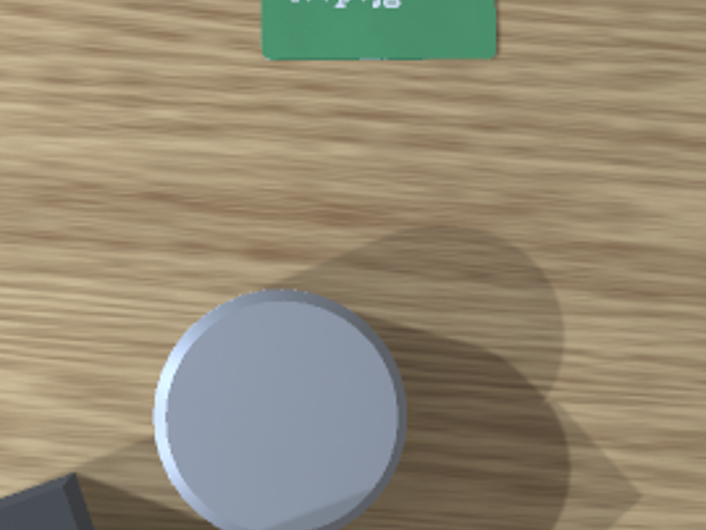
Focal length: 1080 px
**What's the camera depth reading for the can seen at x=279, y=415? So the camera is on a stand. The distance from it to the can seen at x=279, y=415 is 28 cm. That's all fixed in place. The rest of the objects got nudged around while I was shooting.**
28 cm

